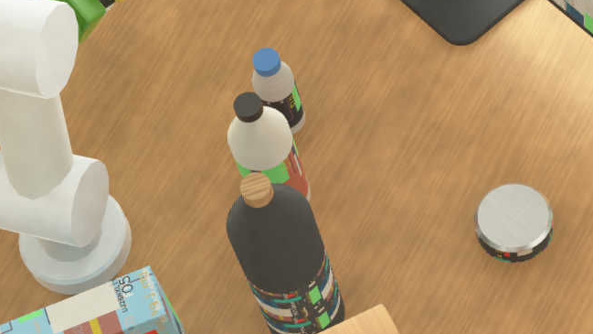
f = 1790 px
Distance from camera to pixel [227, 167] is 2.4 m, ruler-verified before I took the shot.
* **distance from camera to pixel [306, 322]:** 2.2 m
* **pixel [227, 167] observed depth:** 2.4 m
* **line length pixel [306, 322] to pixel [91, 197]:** 0.3 m
